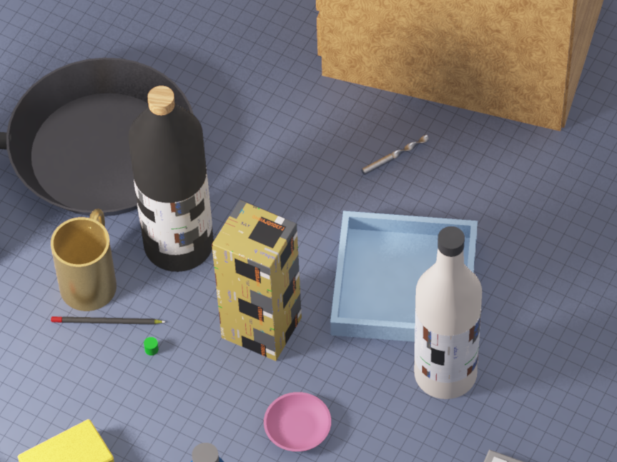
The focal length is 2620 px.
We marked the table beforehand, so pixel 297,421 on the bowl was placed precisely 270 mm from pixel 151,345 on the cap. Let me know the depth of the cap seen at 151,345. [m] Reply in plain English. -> The distance between the lens and the cap seen at 151,345 is 4.2 m.
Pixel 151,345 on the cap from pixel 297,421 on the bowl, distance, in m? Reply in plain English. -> Pixel 151,345 on the cap and pixel 297,421 on the bowl are 0.27 m apart.
